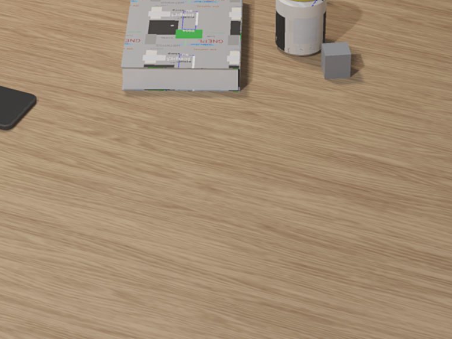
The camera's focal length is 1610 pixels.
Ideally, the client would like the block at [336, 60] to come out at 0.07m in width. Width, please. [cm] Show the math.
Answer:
Distance ≈ 198.0 cm
Endpoints: (321, 60), (350, 60)
Apparent span = 350 - 321 = 29 px
True span = distance · apparent span / focal length = 198.0 · 29 / 1610 = 3.6 cm
